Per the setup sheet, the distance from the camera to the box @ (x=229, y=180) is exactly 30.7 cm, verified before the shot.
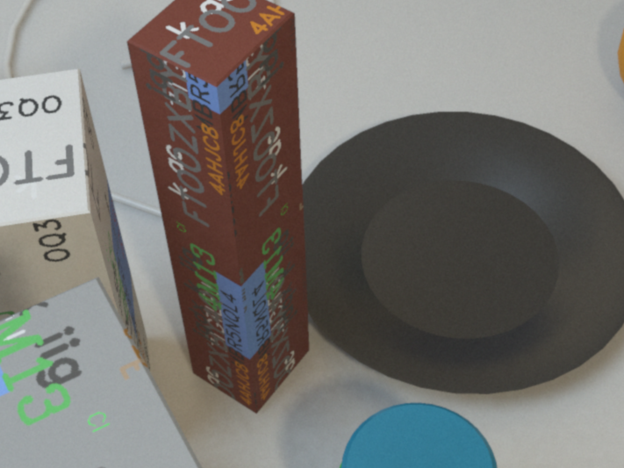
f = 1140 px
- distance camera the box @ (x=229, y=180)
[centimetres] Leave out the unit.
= 30.7
